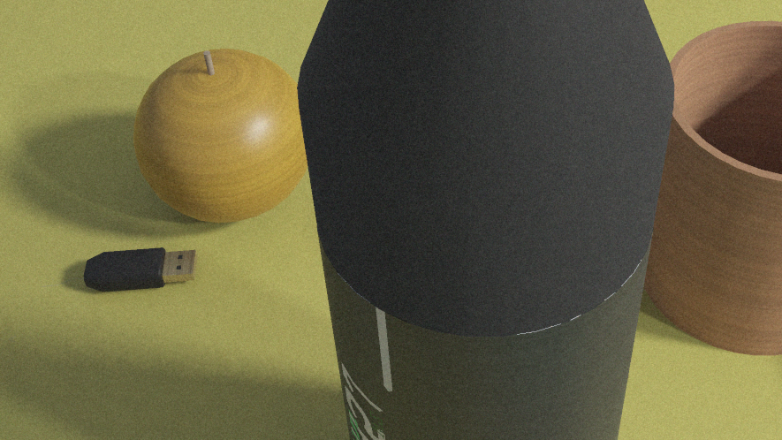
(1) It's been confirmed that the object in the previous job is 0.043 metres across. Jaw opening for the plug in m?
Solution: 0.016 metres
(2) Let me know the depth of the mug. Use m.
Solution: 0.337 metres
